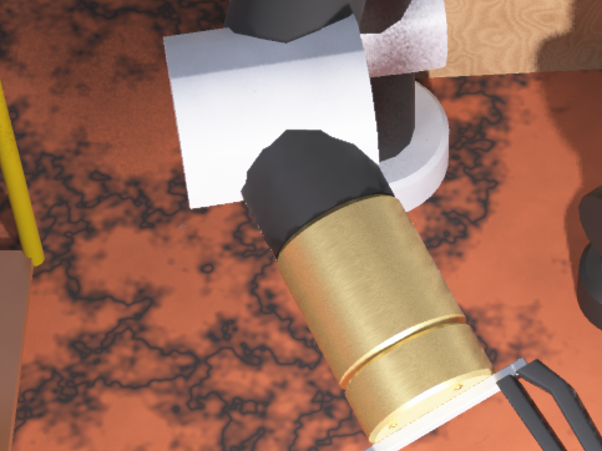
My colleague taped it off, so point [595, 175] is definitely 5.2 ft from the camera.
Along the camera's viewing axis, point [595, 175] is 5.2 ft out.
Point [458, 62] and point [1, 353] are 1.4 ft apart.
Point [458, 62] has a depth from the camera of 5.4 ft.
